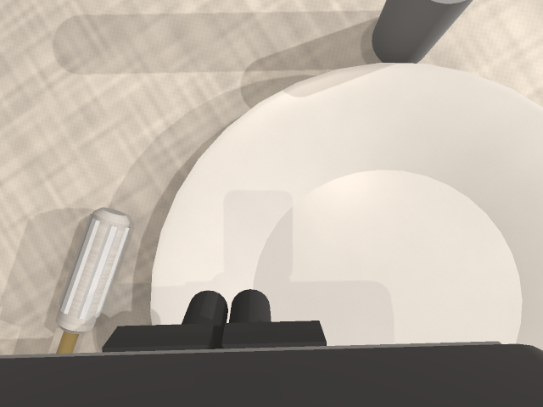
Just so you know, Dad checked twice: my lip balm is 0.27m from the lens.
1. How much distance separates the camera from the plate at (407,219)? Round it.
Estimated at 0.21m.
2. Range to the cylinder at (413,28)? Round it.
Somewhere near 0.16m.
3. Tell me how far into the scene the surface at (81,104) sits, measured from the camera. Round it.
Maybe 0.22m.
